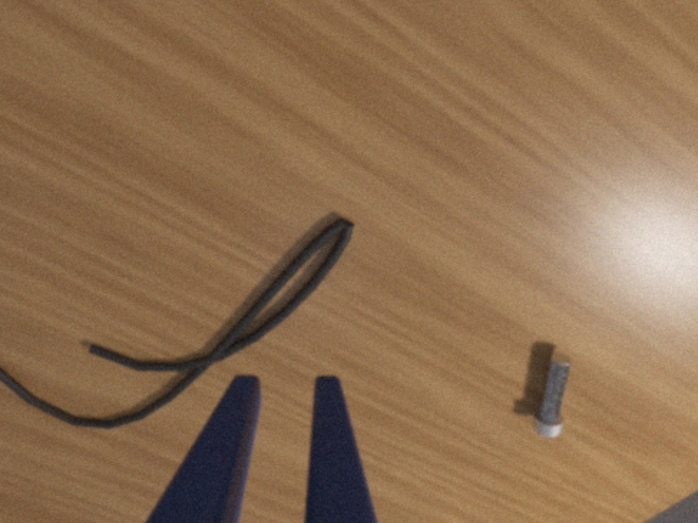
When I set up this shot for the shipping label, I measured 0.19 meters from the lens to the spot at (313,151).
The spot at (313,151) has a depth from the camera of 0.19 meters.
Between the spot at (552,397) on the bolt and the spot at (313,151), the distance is 0.18 meters.
